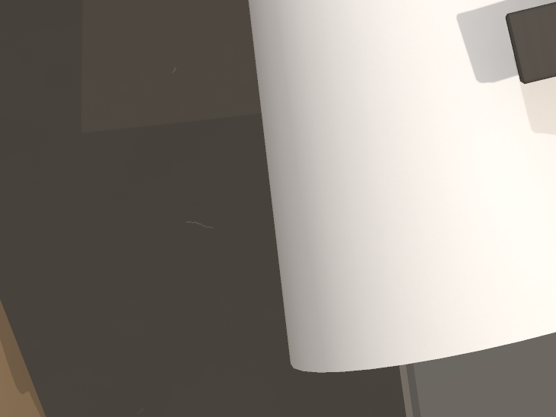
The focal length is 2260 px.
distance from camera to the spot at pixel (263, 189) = 1.416 meters.
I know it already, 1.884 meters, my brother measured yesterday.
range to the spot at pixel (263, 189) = 1.884 meters.
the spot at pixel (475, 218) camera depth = 0.546 meters.
